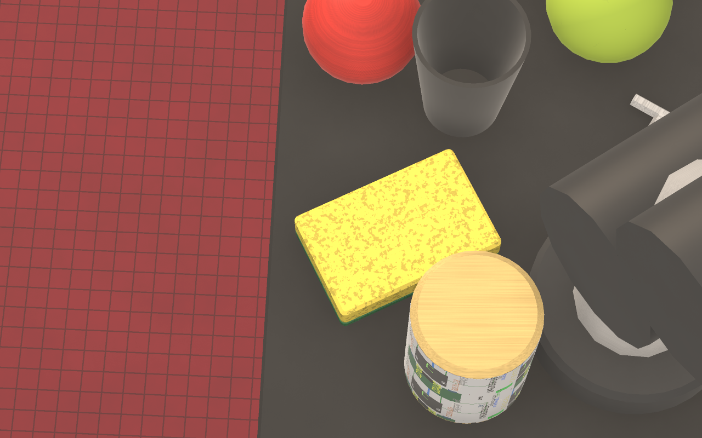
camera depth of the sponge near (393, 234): 1.09 m.
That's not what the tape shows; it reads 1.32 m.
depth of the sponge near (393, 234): 1.32 m.
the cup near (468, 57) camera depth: 1.38 m.
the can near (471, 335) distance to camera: 1.19 m.
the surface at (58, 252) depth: 2.15 m.
